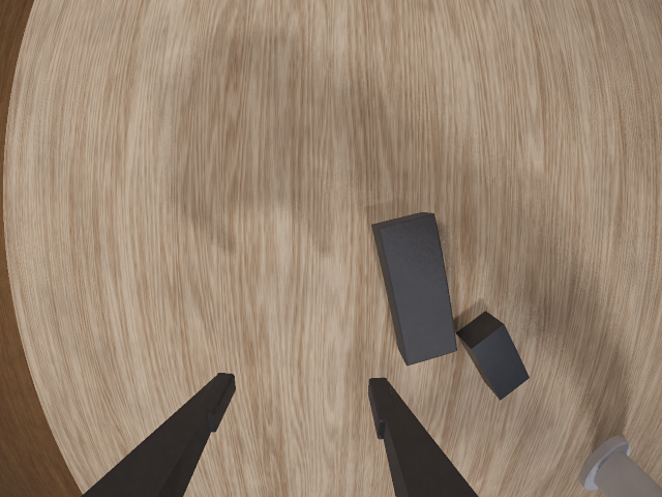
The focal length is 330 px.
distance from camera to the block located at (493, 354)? The camera is 22.3cm from the block located at (493, 354).
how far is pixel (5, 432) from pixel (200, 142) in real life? 228cm
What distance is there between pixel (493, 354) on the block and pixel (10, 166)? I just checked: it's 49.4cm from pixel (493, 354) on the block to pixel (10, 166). I get 49.4cm.
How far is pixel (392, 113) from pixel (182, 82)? 16.8cm
